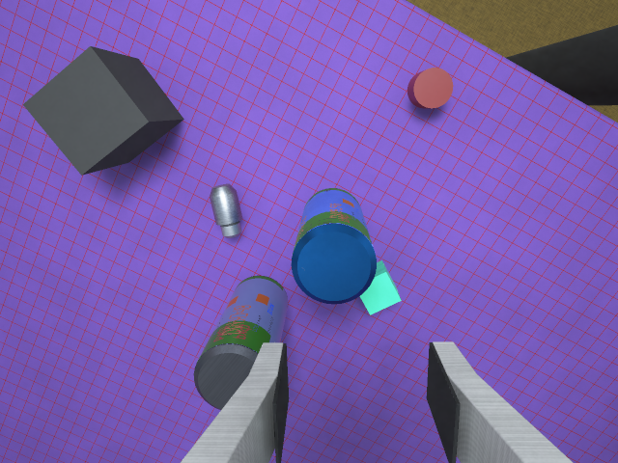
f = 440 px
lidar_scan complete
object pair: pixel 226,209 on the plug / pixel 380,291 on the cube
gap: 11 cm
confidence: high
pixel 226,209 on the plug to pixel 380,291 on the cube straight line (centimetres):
11
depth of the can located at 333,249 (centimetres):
19.6
